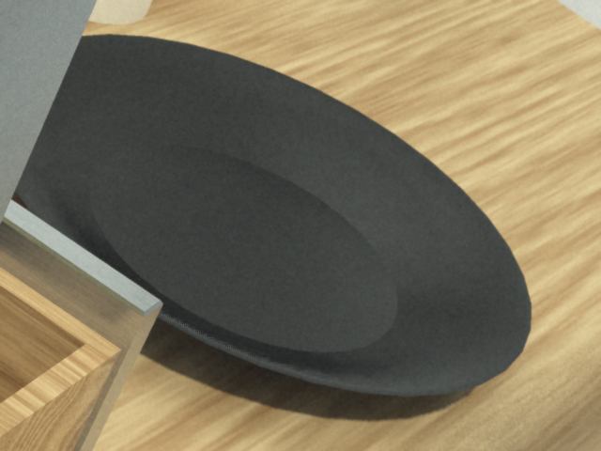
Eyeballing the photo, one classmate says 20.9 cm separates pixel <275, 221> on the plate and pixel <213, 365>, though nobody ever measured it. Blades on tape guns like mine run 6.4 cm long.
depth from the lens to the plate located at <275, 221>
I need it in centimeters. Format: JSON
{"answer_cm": 93.1}

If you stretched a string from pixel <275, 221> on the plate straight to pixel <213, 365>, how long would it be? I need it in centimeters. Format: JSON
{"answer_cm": 11.1}

